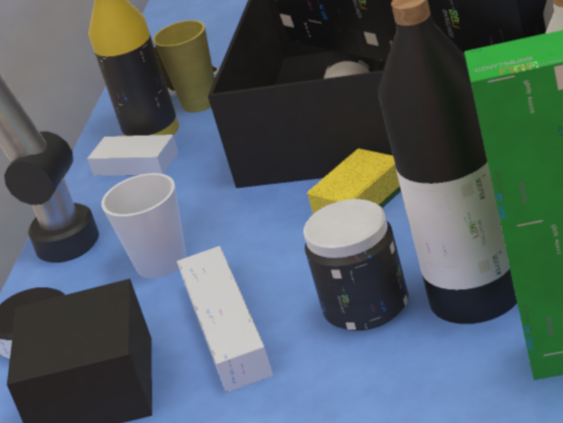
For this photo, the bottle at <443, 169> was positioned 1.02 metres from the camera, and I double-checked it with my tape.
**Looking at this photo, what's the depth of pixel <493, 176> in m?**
The camera is 0.94 metres from pixel <493, 176>.

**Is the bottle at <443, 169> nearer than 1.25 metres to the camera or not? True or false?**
True.

